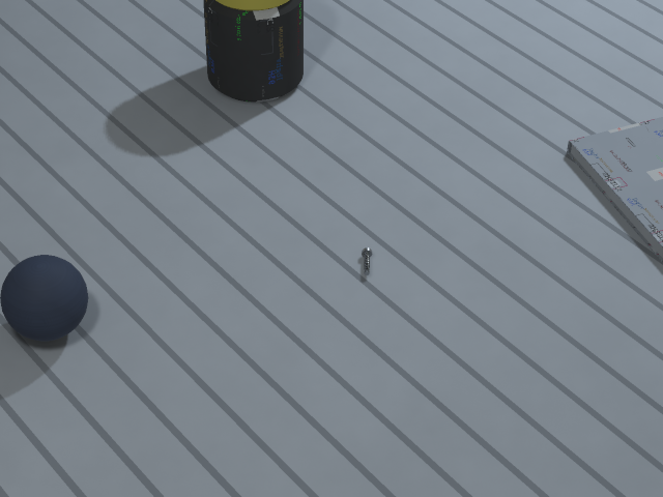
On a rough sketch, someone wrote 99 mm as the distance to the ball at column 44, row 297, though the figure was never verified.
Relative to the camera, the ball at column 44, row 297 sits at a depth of 888 mm.
